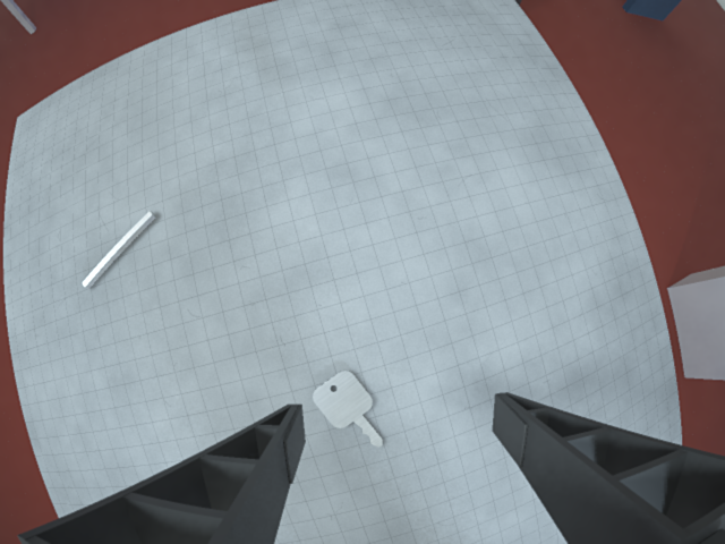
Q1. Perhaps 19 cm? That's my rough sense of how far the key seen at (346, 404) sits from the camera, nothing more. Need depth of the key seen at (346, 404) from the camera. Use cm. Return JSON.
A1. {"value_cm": 19.3}

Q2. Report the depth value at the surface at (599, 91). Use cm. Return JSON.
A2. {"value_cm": 115.5}

